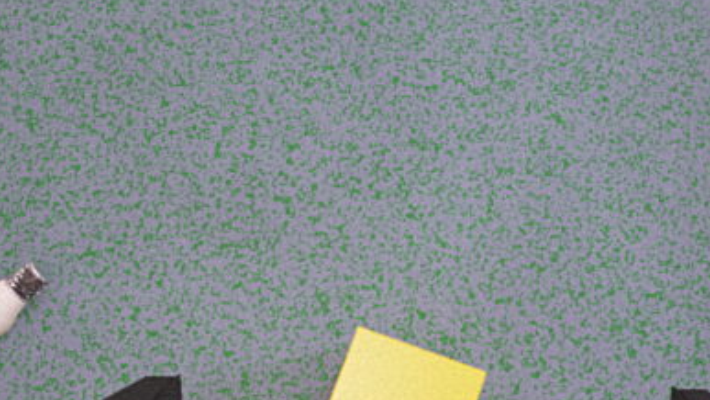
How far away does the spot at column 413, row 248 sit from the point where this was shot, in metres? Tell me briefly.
About 0.345 meters.
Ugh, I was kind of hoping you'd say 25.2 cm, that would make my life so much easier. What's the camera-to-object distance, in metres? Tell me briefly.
About 0.345 meters from the camera.
